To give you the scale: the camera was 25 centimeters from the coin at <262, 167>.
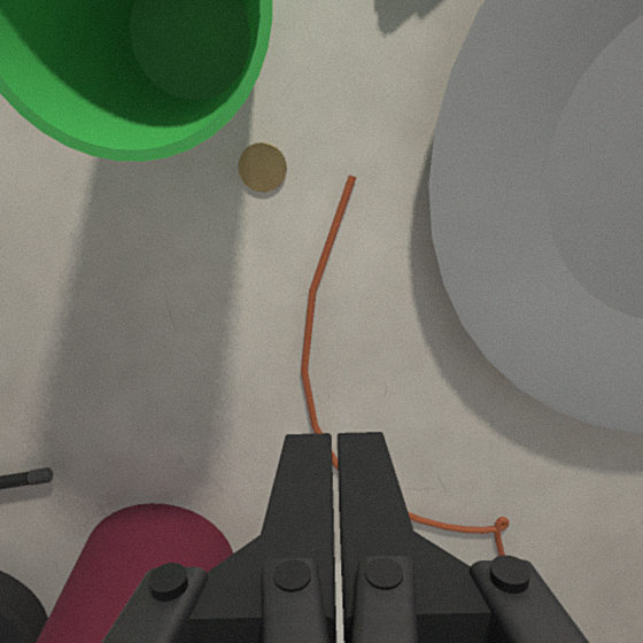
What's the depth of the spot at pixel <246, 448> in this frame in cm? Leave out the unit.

30.4

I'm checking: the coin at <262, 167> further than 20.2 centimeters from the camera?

Yes

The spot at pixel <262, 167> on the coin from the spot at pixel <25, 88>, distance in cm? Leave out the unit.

11.1

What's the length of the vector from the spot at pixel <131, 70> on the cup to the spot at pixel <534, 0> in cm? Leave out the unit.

15.5

